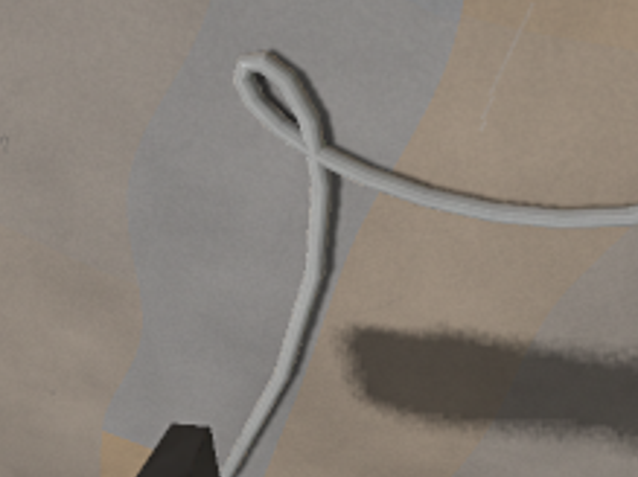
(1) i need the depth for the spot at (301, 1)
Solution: About 12.1 cm
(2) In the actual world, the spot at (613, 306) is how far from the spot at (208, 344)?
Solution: About 8.2 cm
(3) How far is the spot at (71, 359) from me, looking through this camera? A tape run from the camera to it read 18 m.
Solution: I think there's been a mix-up: it looks like 18.5 cm, not 18 m.
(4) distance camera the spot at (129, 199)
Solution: About 15.2 cm
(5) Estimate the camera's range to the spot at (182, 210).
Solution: About 15.1 cm
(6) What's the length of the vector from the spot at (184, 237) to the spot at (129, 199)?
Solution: About 1.3 cm
